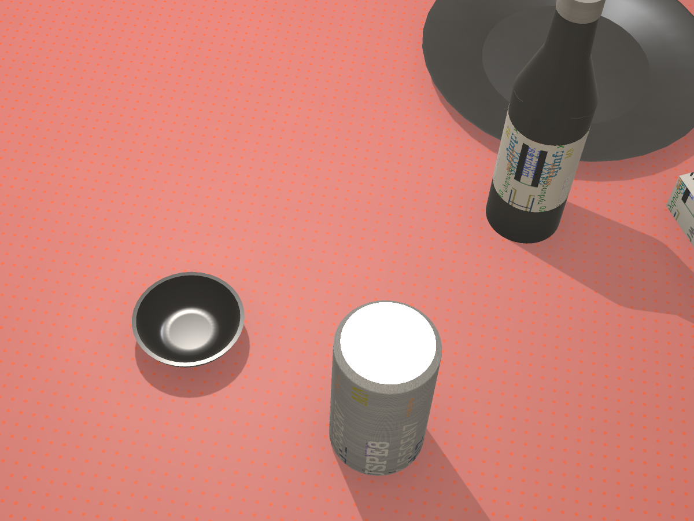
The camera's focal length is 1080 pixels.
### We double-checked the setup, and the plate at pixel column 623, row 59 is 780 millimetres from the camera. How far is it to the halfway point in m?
0.39

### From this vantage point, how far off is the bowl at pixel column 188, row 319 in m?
0.637

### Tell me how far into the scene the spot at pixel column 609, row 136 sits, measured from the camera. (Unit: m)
0.728

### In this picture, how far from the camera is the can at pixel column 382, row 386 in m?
0.508

